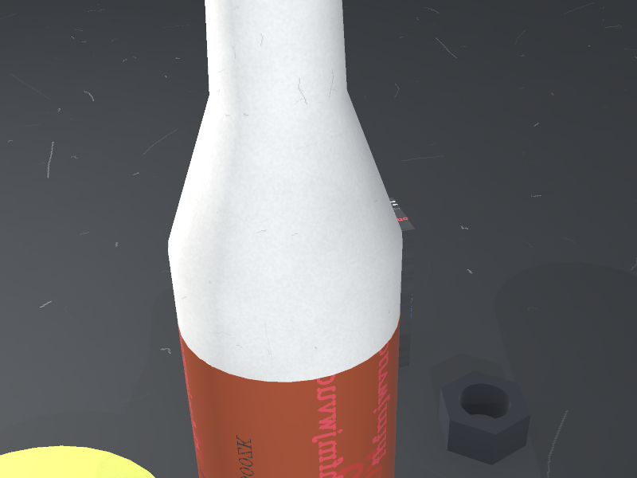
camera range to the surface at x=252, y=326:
0.195 m
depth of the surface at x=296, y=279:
0.189 m
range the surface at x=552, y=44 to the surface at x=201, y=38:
0.318 m
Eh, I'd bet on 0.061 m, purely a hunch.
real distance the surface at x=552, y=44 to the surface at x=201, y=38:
0.318 m
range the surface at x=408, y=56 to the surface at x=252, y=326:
0.566 m
